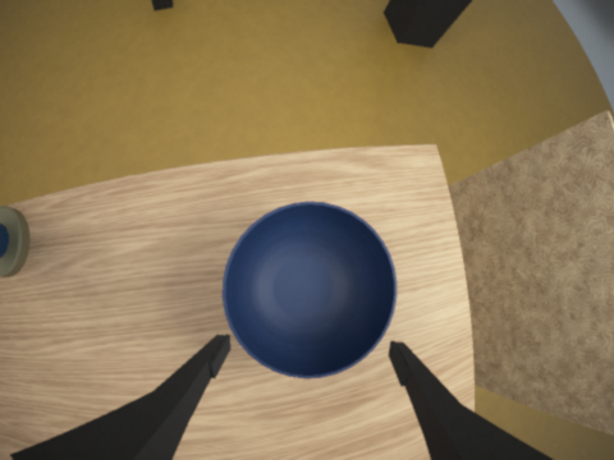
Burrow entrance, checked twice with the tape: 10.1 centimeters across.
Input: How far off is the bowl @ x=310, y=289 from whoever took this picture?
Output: 31.3 centimeters.
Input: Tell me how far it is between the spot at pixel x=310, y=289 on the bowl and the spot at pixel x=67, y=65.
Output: 174.8 centimeters.
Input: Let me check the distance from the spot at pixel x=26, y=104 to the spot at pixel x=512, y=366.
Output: 226.9 centimeters.
